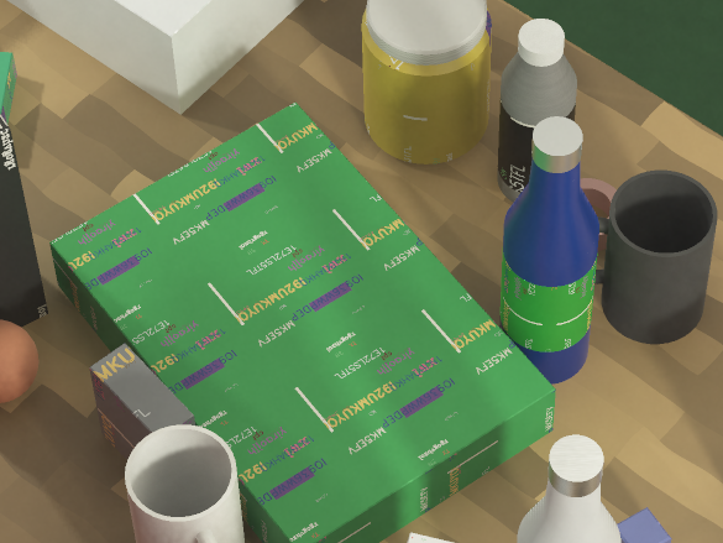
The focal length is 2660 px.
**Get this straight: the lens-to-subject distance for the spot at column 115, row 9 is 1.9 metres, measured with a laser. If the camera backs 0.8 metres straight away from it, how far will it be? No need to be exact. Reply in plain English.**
Going by the figure you gave, it's 2.7 metres.

